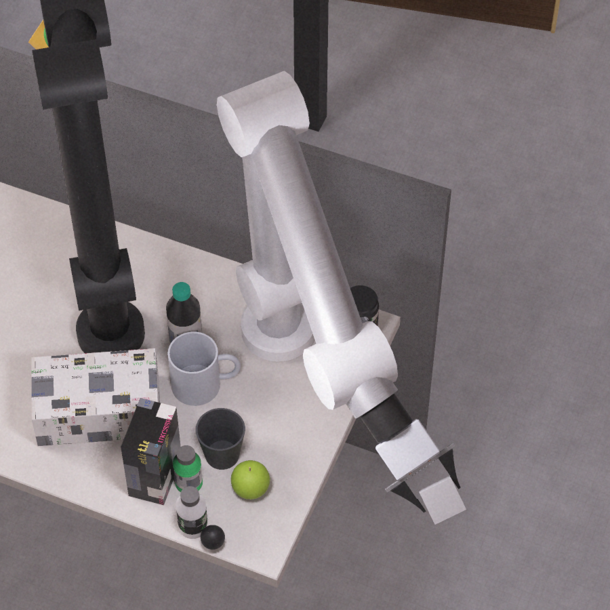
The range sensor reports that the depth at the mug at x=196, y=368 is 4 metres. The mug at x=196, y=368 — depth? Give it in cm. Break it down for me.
Depth ≈ 400.0 cm (from the question)
There's nothing to calculate: the depth is 400.0 cm.
